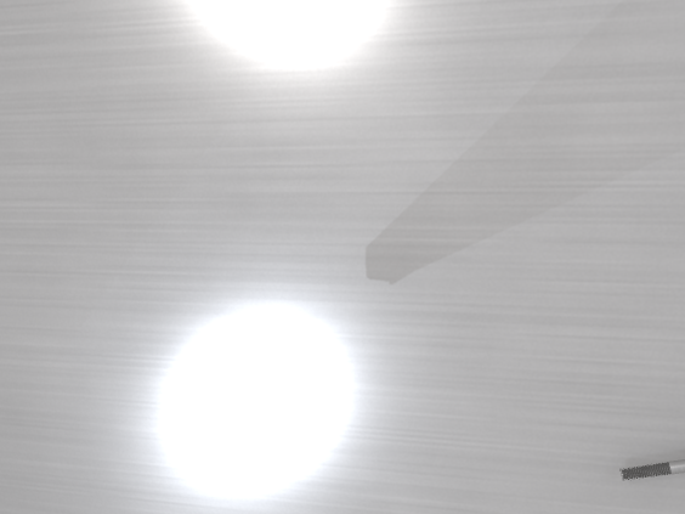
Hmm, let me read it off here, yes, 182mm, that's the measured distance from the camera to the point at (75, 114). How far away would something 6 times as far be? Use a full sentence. That comes to 1092mm.
